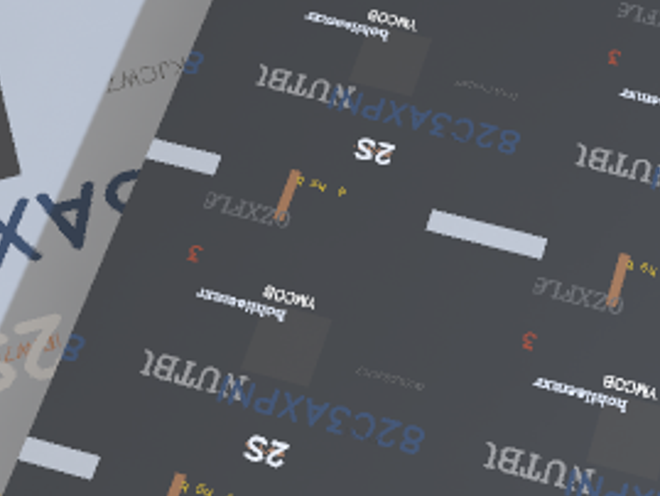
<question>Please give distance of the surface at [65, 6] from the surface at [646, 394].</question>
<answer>16.2cm</answer>
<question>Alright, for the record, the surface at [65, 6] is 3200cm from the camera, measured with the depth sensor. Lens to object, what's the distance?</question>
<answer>That 3200cm doesn't fit this picture. I'd estimate 43cm.</answer>
